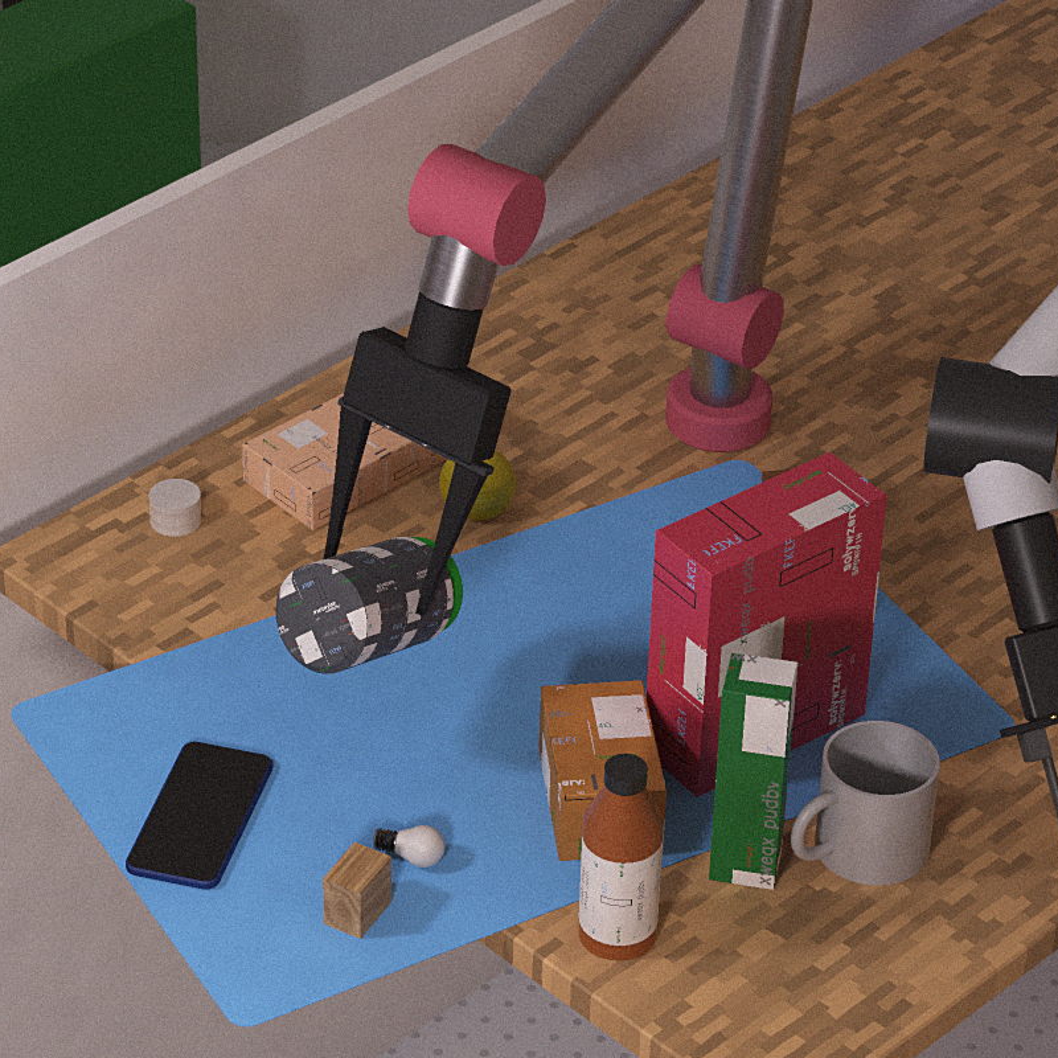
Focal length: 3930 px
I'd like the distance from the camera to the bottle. Around 2.74 meters
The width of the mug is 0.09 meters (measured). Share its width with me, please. 0.09 meters
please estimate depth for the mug Around 2.89 meters
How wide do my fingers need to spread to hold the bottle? Around 0.06 meters
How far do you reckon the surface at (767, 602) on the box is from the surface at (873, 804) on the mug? Around 0.17 meters
